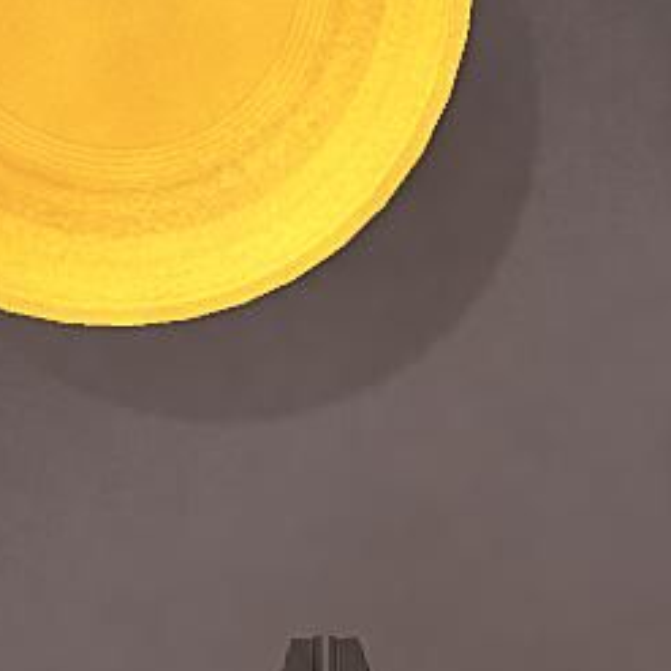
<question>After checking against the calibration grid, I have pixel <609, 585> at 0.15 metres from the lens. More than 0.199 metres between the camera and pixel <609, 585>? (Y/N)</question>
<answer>N</answer>
